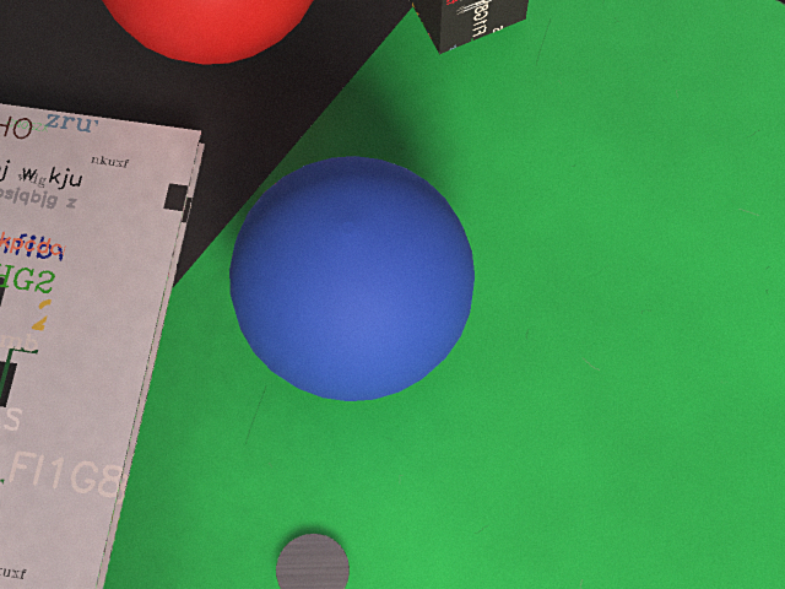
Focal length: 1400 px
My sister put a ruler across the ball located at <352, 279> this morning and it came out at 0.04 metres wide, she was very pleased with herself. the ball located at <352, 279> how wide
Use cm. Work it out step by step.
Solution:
Physical size = 4.0 cm (your figure)
No estimate is needed, so the answer is 4.0 cm.
